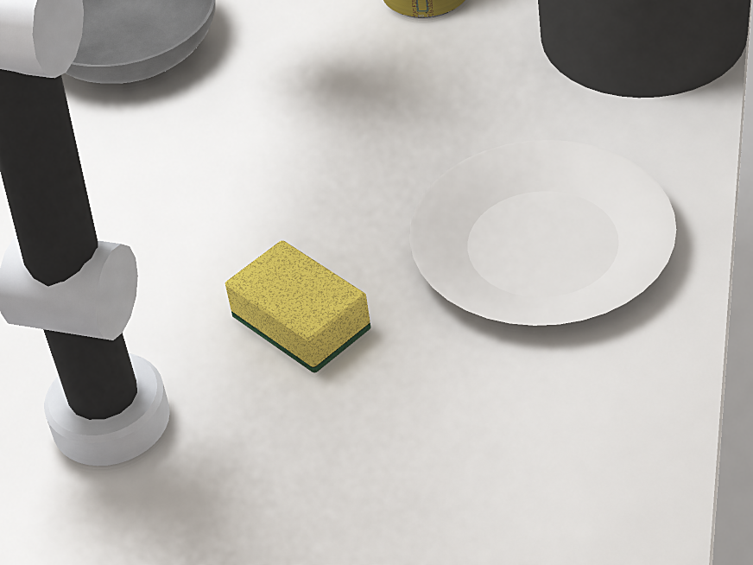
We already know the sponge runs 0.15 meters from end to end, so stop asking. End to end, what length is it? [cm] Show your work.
Physical size ≈ 15.0 cm, as given
No estimate is needed, so the answer is 15.0 cm.
